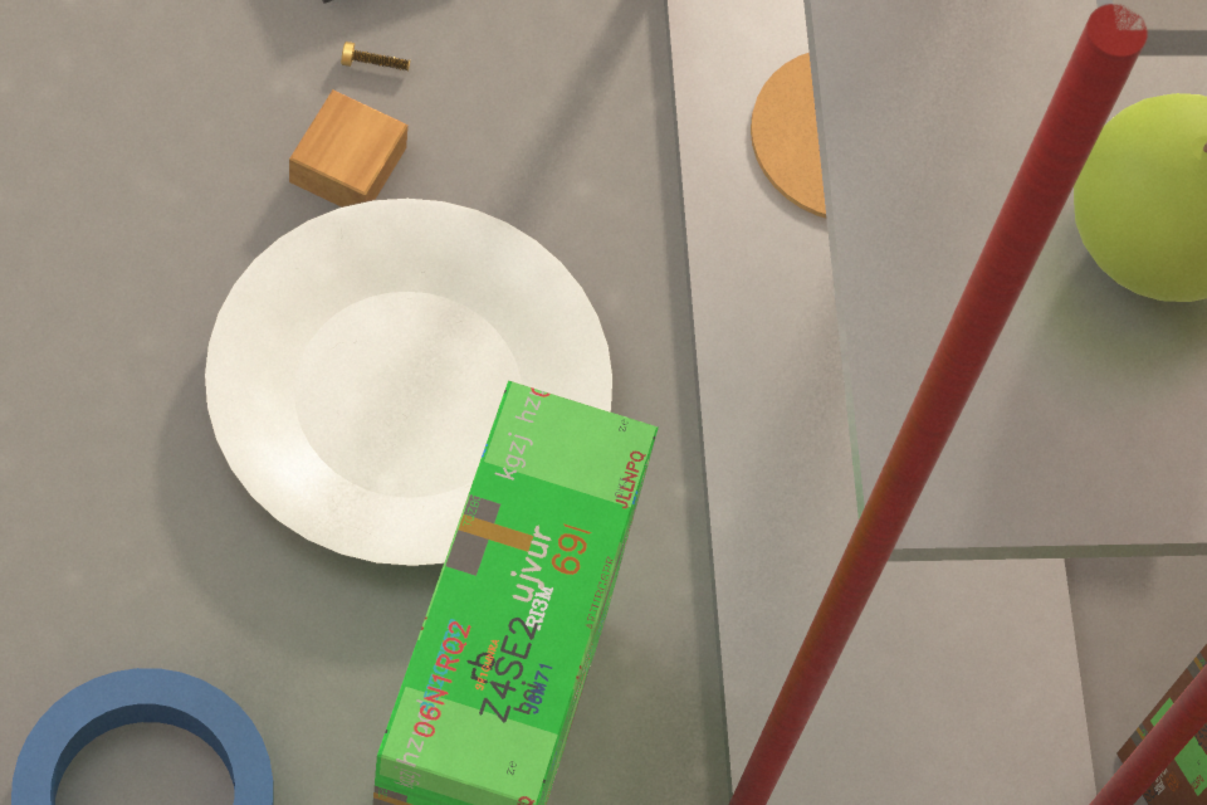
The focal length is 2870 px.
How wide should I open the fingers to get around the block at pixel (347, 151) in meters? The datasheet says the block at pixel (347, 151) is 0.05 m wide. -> 0.05
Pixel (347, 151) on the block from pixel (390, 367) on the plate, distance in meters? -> 0.12
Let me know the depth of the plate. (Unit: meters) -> 1.52
